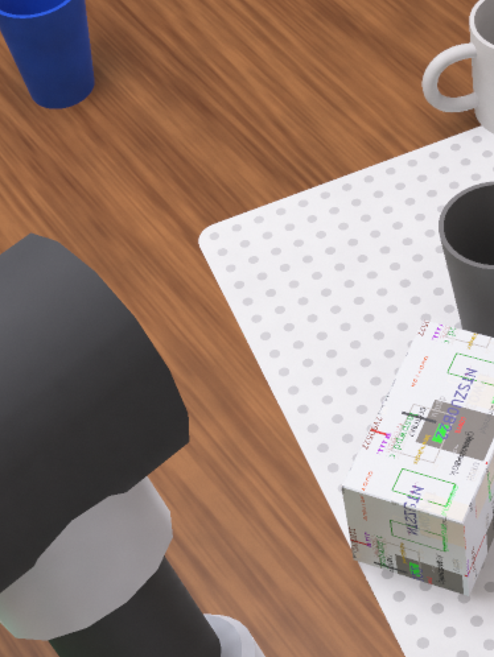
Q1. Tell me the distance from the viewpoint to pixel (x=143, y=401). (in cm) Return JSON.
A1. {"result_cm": 63}

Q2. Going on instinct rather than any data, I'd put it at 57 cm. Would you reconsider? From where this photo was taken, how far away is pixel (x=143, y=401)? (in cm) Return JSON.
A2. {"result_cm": 63}

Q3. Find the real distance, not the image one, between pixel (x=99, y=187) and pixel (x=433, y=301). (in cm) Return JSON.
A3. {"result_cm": 25.3}

